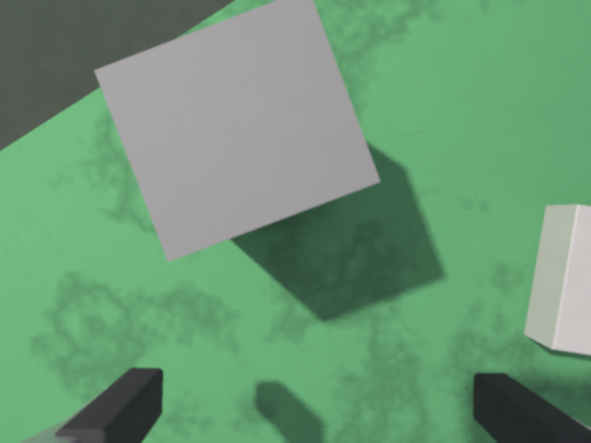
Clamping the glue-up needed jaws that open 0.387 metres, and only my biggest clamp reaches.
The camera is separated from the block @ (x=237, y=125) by 0.087 metres.
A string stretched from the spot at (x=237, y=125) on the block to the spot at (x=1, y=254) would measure 0.157 metres.
